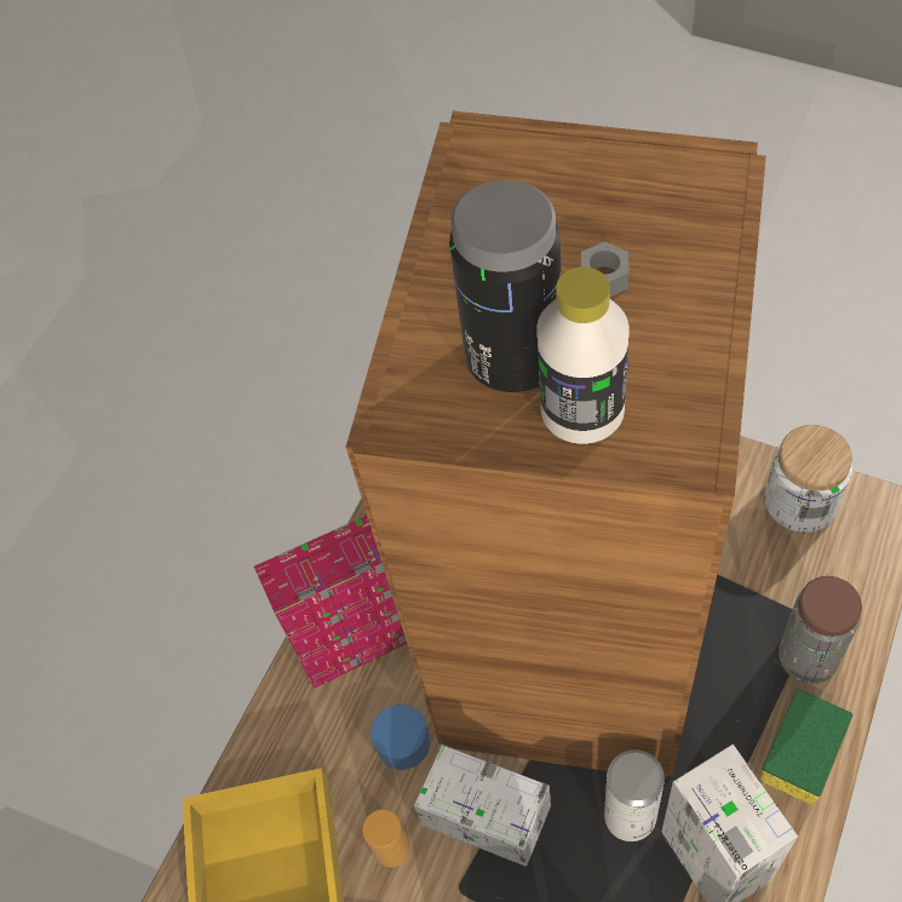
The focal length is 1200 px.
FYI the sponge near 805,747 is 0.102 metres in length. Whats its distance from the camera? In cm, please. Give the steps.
True span = 10.2 cm, as given
Edge pixels: (786, 792), (825, 701)
Span in the image = √((825 - 786)² + (792 - 701)²) = 99 px
Distance from the camera = focal length · true span / span in the image = 1200 · 10.2 / 99 = 123.6 cm
